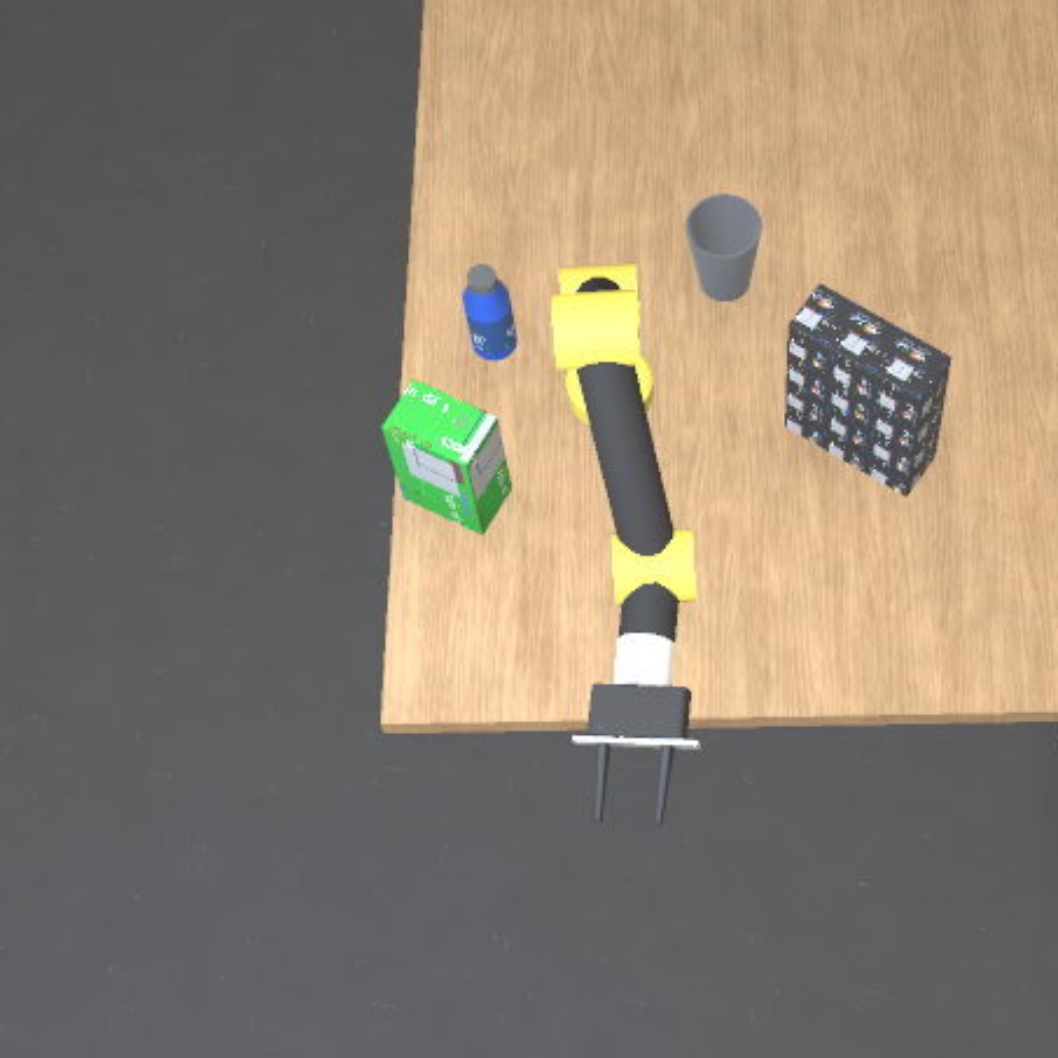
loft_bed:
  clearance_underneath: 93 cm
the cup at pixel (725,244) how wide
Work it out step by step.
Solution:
Depth ≈ 235.4 cm
Edge pixels: (690, 247), (757, 247)
Size in the image = 757 - 690 = 67 px
Focal length ≈ 2190 px
True size = depth × size in the image / focal length = 235.4 × 67 / 2190 = 7.2 cm
